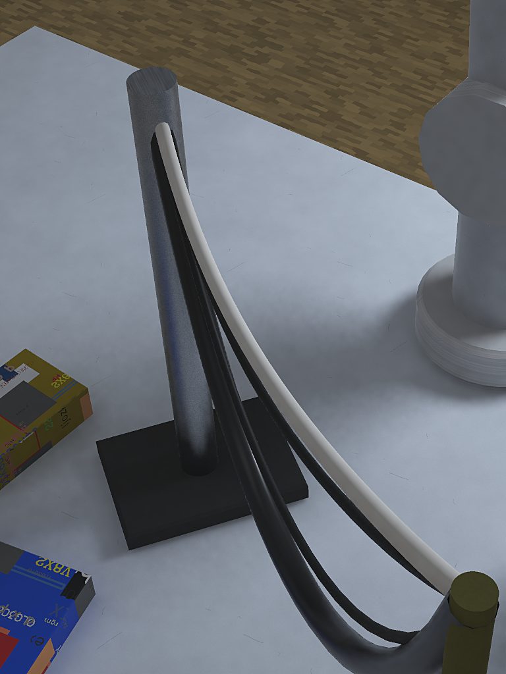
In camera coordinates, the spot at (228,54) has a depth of 284.6 cm.
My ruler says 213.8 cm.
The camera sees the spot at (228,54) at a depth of 213.8 cm.
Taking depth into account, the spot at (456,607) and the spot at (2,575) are 35 cm apart.
